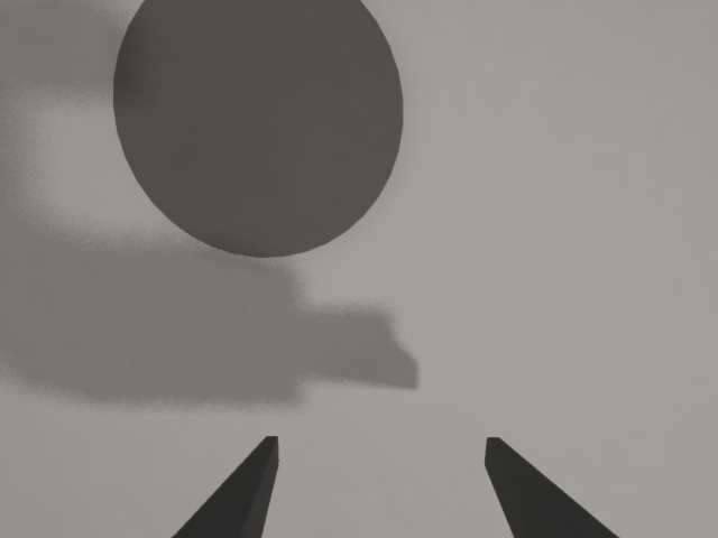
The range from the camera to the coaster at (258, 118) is 12.3 cm.
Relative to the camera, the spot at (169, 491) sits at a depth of 15.7 cm.
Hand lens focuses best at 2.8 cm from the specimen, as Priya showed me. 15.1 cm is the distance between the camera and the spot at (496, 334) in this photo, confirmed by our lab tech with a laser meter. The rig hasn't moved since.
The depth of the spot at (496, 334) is 15.1 cm.
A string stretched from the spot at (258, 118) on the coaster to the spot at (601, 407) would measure 18.4 cm.
